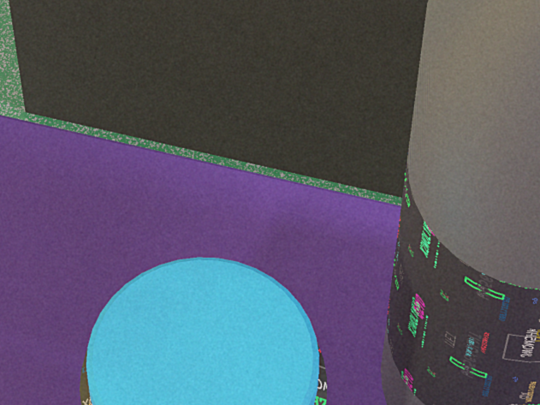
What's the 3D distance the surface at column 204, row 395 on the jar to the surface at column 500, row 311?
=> around 97 millimeters
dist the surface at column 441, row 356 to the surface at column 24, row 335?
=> around 178 millimeters
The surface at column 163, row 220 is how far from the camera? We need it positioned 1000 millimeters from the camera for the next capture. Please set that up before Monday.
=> around 910 millimeters
